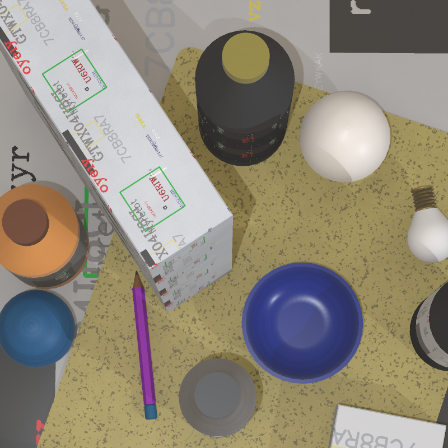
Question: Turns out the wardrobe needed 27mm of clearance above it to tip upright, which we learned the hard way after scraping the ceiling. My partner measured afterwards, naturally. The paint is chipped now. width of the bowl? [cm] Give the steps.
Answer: Distance ~ 117.2 cm
Opposite edges: (242, 323), (362, 323)
Size in the image = 362 - 242 = 120 px
Focal length ~ 1610 px
Physical size = distance * size in the image / focal length = 117.2 * 120 / 1610 = 8.7 cm
